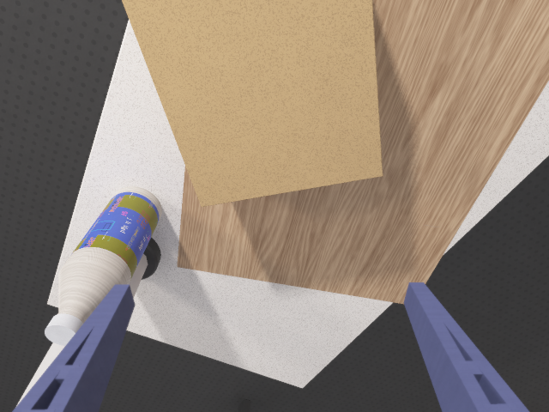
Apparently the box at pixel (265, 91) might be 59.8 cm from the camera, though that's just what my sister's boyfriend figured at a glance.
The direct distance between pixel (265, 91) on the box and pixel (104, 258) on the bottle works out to 23.8 cm.
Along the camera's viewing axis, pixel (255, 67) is 32.1 cm out.
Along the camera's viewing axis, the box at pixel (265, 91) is 33.2 cm out.
